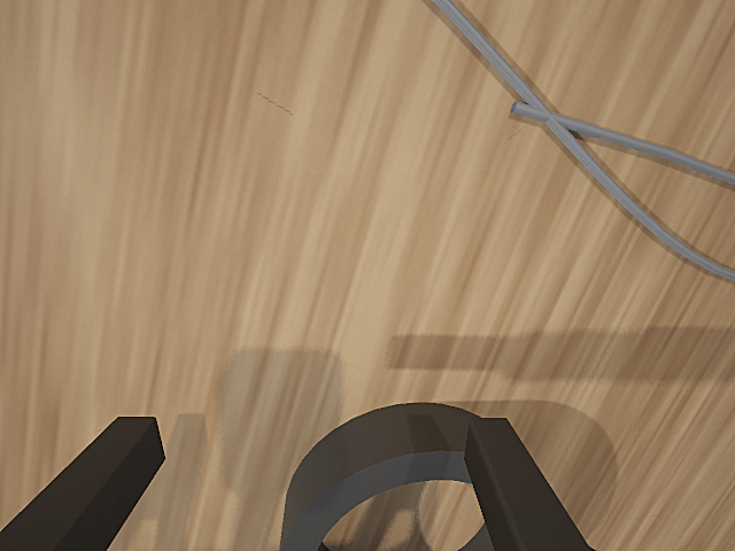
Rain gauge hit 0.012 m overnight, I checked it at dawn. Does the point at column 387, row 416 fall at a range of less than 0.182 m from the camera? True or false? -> True
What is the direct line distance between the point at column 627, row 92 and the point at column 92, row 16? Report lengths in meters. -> Just about 0.151 m.
